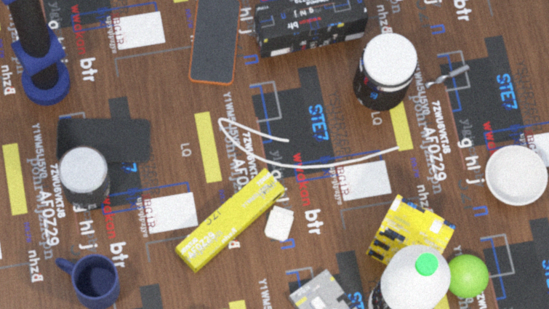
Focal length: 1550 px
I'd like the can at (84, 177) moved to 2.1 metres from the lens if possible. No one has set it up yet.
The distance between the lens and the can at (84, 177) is 2.33 metres.
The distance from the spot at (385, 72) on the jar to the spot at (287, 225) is 0.28 metres.
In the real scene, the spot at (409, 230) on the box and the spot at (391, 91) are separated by 0.24 metres, point to point.
